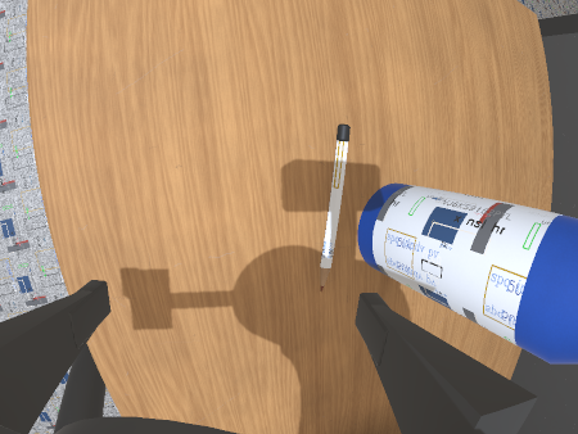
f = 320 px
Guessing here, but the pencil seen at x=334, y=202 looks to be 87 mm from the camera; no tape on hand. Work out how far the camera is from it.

Approx. 175 mm.

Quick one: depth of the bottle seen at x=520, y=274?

Approx. 95 mm.

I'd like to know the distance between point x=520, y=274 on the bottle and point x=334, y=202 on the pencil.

Approx. 105 mm.

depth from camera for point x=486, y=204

Approx. 128 mm.

